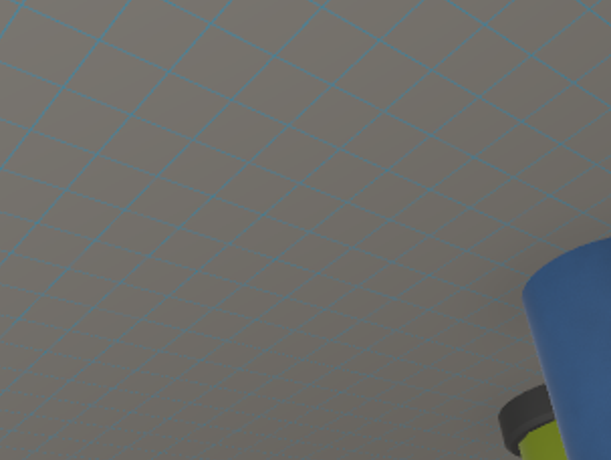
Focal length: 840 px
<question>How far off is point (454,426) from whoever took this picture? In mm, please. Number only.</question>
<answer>525</answer>
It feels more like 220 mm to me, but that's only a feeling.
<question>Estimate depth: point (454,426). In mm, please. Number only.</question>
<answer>525</answer>
